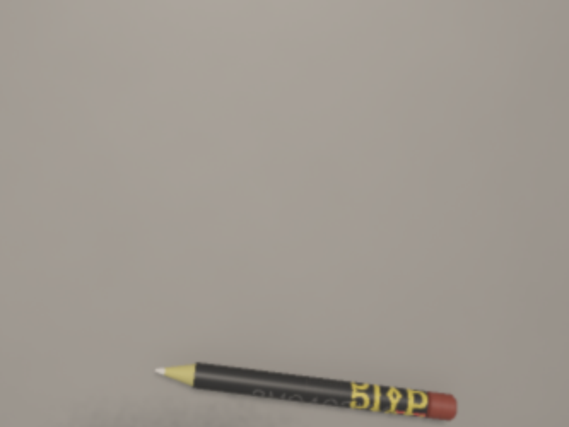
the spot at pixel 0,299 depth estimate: 20.4 cm.
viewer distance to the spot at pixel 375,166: 20.6 cm.
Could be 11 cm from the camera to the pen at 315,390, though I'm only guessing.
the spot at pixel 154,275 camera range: 20.6 cm.
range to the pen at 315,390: 20.8 cm.
